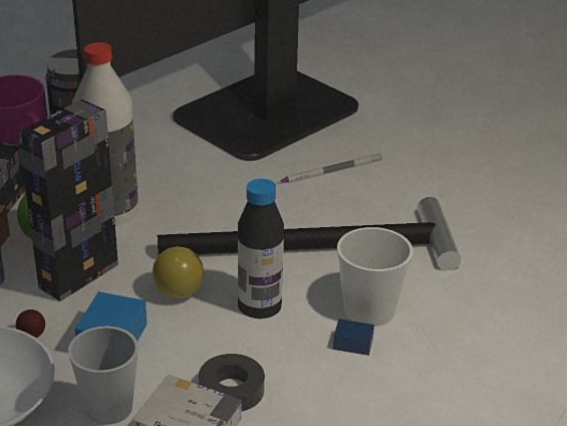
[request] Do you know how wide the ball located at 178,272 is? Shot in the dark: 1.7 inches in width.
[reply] about 2.1 inches
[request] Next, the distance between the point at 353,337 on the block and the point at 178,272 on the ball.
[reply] about 7.8 inches
